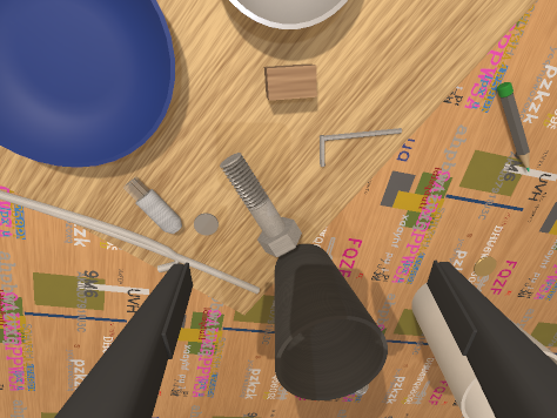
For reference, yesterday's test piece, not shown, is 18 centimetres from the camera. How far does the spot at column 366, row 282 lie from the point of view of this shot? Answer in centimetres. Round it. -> 35 centimetres
